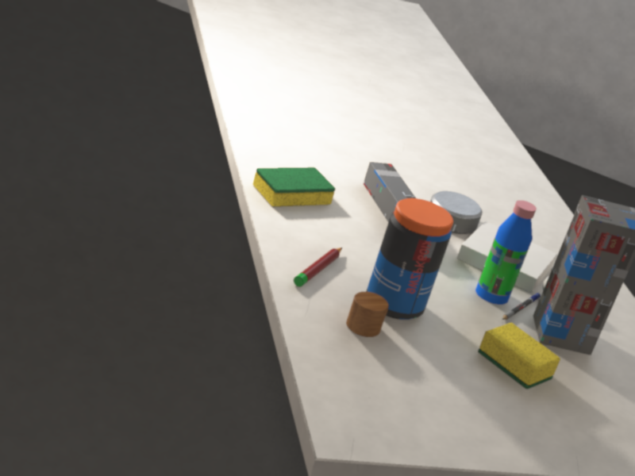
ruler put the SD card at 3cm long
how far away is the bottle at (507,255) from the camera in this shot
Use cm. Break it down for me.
Actual size ~ 15.6 cm
Opposite edges: (489, 301), (527, 201)
Size in pixels = sqrt((527 - 489)**2 + (301 - 201)**2) = 107 px
Focal length ~ 1170 px
Depth = focal length * actual size / size in pixels = 1170 * 15.6 / 107 = 170.6 cm
